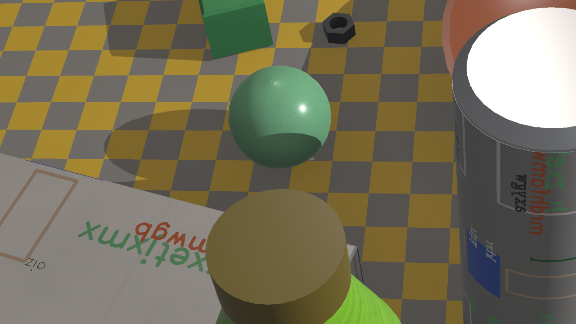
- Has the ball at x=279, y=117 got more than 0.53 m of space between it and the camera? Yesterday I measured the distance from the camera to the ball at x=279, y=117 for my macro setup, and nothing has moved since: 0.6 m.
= Yes.
